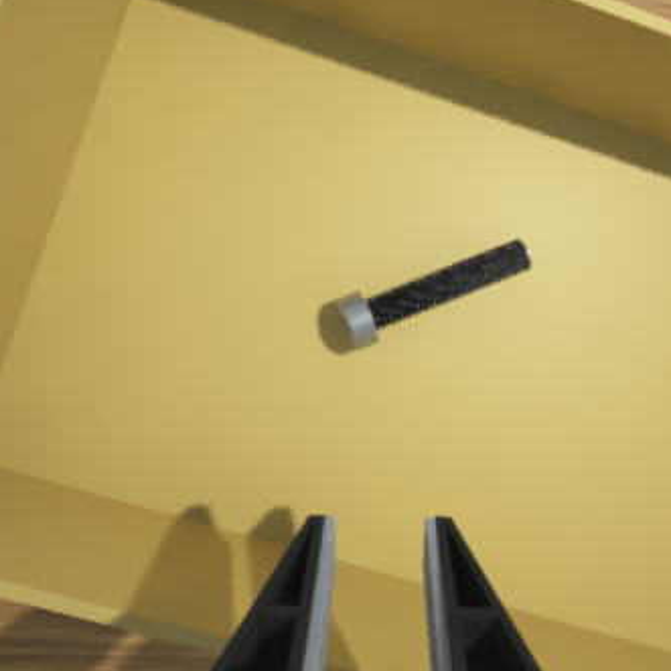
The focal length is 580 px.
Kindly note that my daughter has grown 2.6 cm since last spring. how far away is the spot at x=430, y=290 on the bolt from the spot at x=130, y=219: I get 10.3 cm.
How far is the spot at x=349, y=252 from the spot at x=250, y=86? Roughly 6.7 cm.
